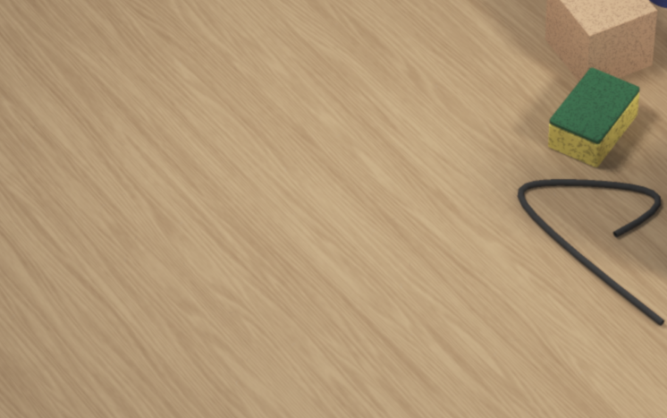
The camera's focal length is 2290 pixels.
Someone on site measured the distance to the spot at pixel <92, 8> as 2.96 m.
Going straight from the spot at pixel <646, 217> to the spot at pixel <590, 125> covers 0.13 m.
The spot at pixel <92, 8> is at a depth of 2.96 m.
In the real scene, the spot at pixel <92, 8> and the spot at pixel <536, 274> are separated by 0.71 m, point to point.
